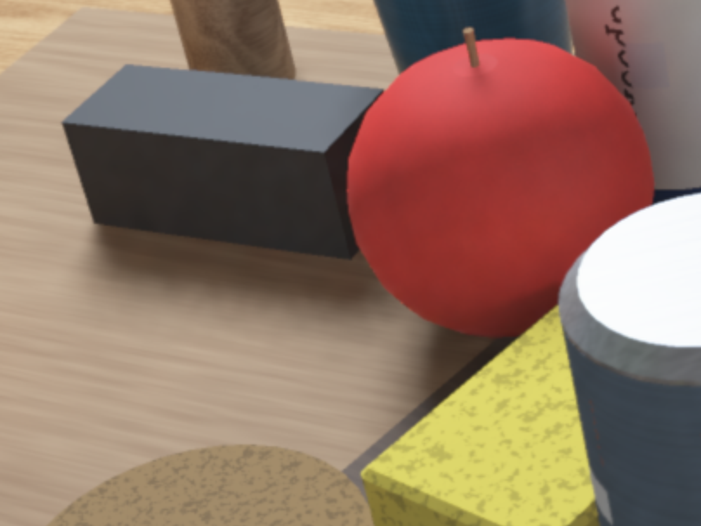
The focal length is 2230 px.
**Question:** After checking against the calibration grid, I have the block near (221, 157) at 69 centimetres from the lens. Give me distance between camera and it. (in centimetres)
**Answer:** According to the information above, 69 centimetres.

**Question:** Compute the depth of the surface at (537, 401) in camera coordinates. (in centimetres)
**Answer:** The depth is 54.6 centimetres.

